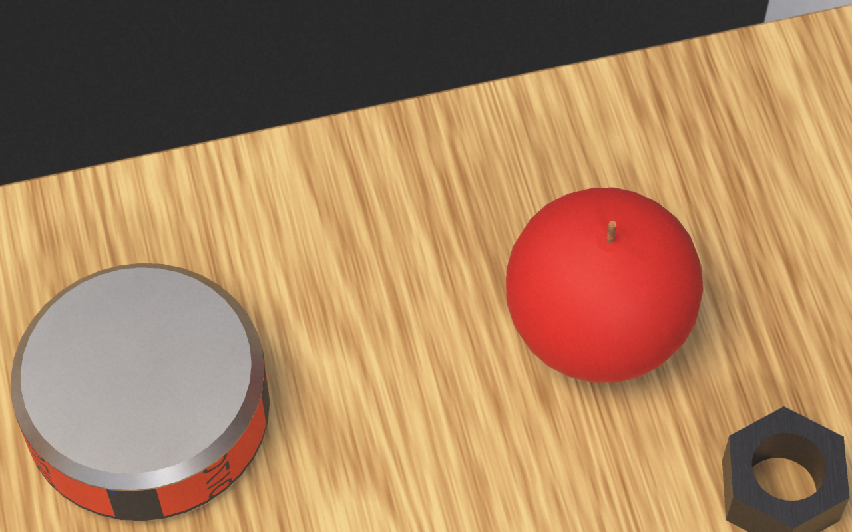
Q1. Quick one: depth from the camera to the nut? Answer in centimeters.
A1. Seen from the camera, the nut lies at a depth of 72 centimeters.

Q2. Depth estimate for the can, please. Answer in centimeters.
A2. The depth of the can is 71 centimeters.

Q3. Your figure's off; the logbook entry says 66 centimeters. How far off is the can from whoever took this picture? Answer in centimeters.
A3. Relative to the camera, the can sits at a depth of 66 centimeters.

